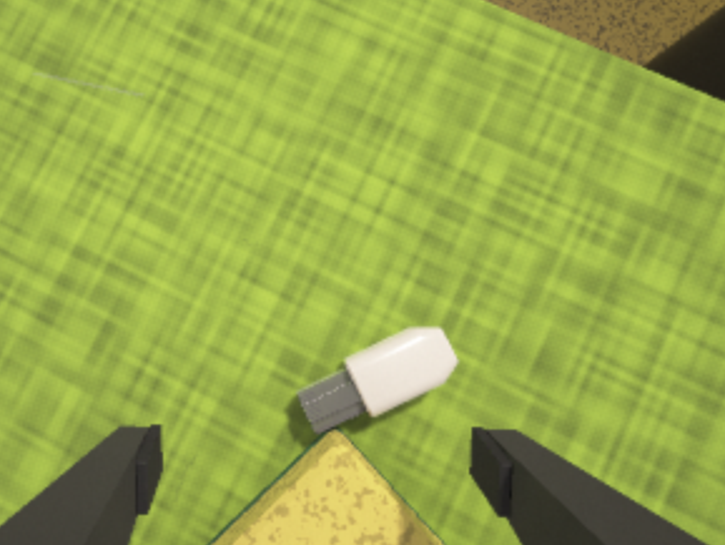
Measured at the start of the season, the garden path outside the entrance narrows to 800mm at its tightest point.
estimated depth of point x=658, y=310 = 185mm
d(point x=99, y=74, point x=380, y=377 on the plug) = 124mm
